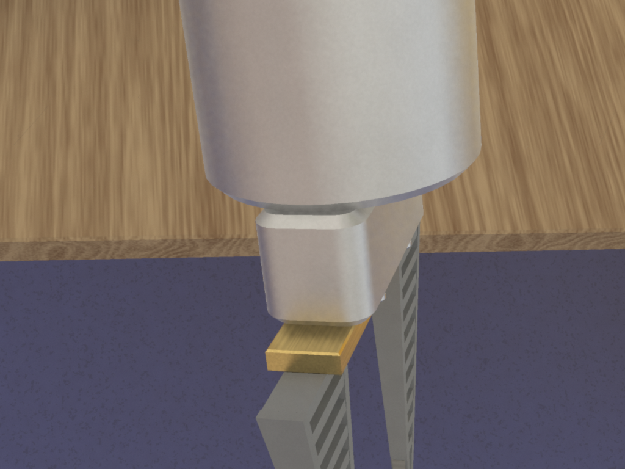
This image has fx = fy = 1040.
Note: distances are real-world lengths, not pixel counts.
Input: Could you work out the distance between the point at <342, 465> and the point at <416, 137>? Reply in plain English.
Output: About 86 mm apart.
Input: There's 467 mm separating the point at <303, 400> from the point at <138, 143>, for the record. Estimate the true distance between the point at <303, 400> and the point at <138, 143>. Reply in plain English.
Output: It's 467 mm.
